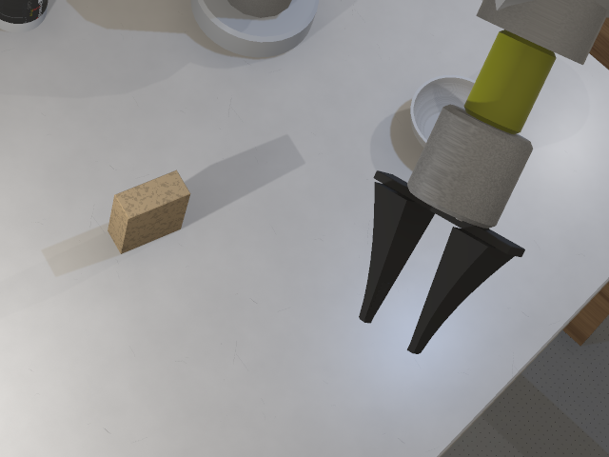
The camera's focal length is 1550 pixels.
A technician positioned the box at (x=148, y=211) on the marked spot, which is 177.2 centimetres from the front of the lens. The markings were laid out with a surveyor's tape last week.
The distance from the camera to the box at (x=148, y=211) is 177.2 centimetres.
